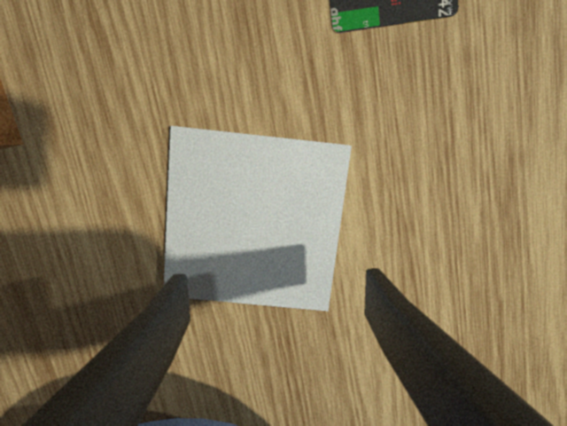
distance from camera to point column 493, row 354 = 187 mm
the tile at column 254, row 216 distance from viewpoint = 167 mm
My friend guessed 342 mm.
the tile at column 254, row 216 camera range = 167 mm
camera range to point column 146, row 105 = 159 mm
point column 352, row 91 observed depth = 159 mm
